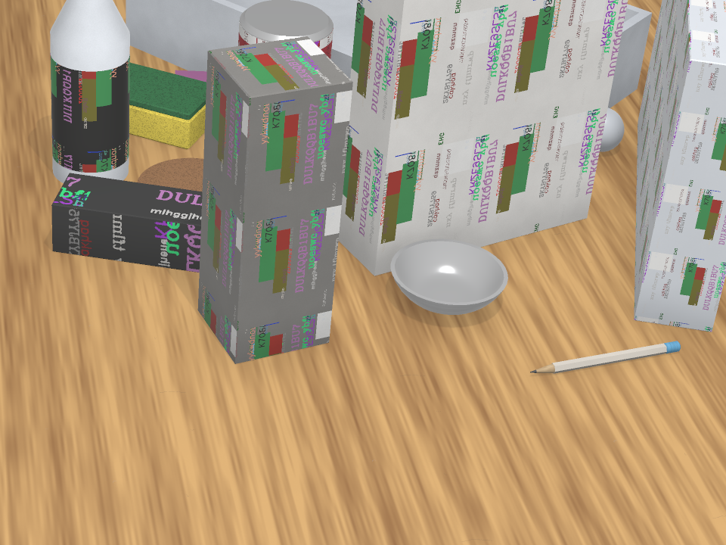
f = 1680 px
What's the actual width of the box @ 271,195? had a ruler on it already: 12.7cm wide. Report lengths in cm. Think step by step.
Actual size = 12.7 cm (your figure)
Answer: 12.7 cm
